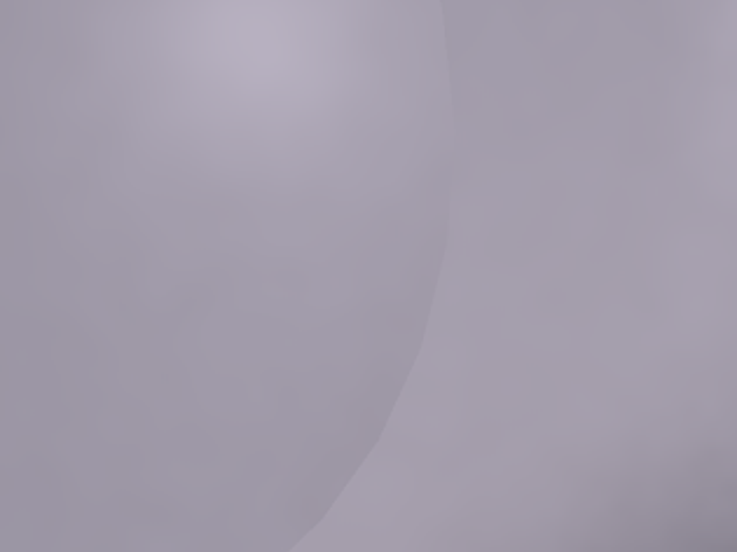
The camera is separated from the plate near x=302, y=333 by 12.4 centimeters.
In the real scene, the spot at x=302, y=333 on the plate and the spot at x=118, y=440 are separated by 2.4 centimeters, point to point.
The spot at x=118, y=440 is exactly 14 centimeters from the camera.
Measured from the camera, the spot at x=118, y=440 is 14 centimeters away.
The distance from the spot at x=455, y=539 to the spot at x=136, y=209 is 5.1 centimeters.
